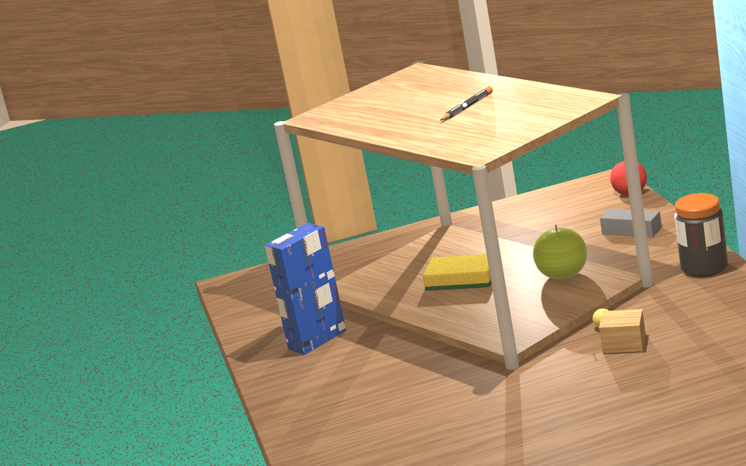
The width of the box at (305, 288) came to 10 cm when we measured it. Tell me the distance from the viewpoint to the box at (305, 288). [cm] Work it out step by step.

Physical size: about 10.0 cm (your figure)
Edges: (276, 295), (336, 282)
Size in pixels = sqrt((336 - 276)^2 + (295 - 282)^2) = 61 px
Focal length: about 1620 px
Distance = focal length * physical size / size in pixels = 1620 * 10.0 / 61 = 265.6 cm
